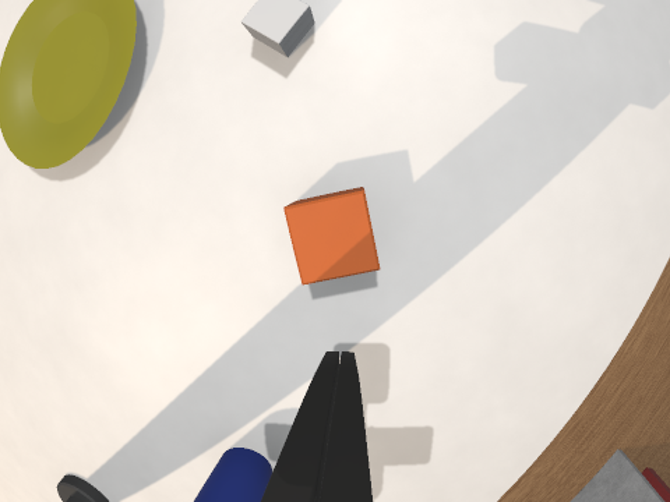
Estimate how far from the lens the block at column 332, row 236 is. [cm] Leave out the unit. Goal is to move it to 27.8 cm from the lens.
20.6
